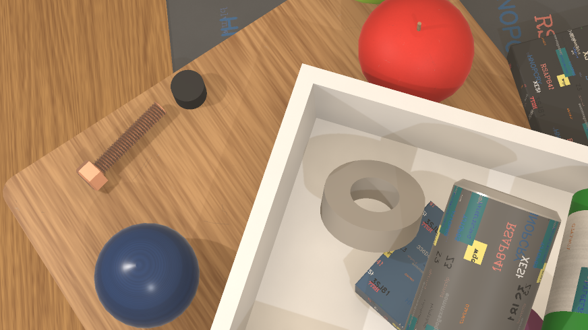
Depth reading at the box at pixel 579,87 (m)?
The camera is 0.846 m from the box at pixel 579,87.
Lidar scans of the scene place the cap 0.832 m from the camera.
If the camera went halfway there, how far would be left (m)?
That would be 0.416 m.
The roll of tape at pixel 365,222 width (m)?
0.062 m wide.
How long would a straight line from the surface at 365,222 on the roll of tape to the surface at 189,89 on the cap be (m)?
I get 0.162 m.
